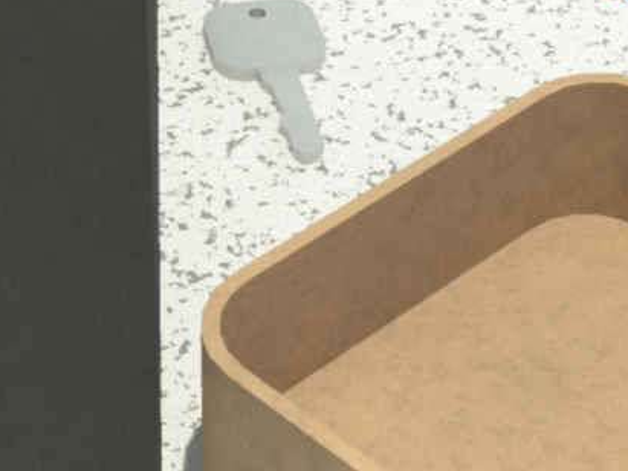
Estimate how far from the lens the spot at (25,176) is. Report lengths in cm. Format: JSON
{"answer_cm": 40.2}
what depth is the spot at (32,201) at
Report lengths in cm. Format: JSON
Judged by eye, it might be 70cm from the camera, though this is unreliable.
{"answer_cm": 40.6}
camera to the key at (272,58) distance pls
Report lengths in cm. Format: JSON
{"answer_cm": 55}
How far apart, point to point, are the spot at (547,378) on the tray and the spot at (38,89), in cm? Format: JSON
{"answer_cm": 13.1}
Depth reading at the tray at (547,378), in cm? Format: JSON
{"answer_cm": 47.3}
